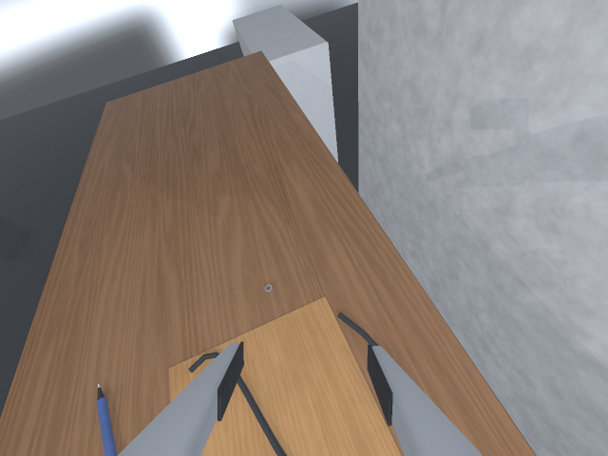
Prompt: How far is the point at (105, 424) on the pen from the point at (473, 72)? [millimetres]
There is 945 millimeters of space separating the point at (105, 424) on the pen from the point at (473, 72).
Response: 945 millimeters

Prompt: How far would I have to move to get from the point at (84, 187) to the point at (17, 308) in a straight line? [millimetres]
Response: around 1970 millimeters

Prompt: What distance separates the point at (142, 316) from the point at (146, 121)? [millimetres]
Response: around 657 millimeters

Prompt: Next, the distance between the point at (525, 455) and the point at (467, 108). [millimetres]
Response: around 713 millimeters

